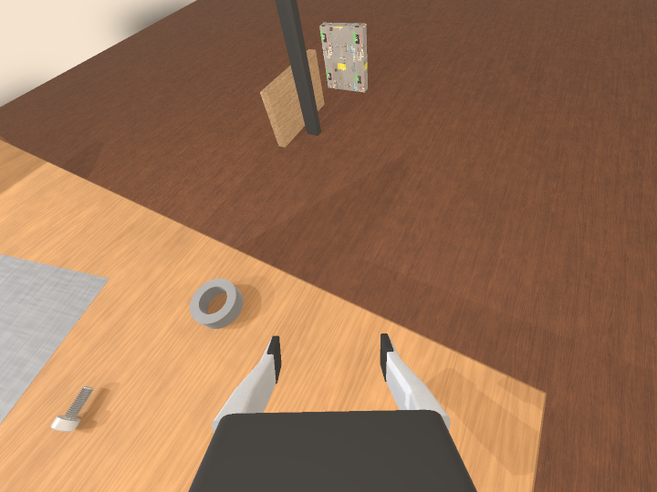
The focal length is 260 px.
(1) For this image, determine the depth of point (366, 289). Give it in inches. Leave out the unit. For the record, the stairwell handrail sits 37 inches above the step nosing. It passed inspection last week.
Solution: 45.4
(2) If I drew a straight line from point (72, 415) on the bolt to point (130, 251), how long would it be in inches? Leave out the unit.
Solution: 7.8
